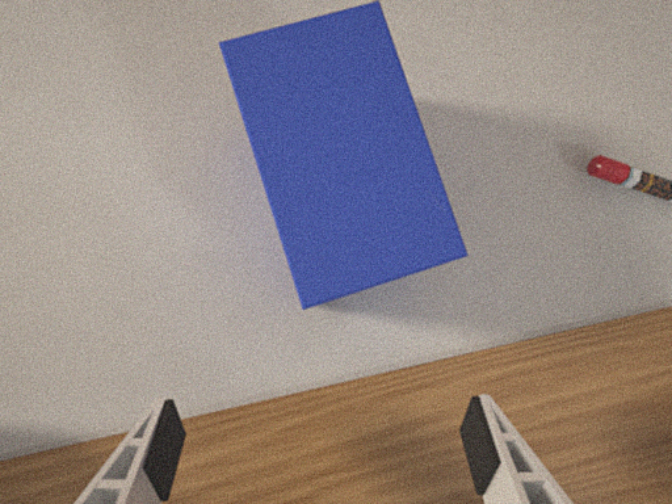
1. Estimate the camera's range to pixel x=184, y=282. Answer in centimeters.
15 cm.
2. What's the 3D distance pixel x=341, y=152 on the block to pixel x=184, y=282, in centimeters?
7.9 cm.
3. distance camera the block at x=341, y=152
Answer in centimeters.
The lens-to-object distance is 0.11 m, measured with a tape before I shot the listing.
11 cm.
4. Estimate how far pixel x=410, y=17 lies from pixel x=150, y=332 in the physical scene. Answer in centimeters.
15.9 cm.
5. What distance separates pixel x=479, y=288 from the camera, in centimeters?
16.2 cm.
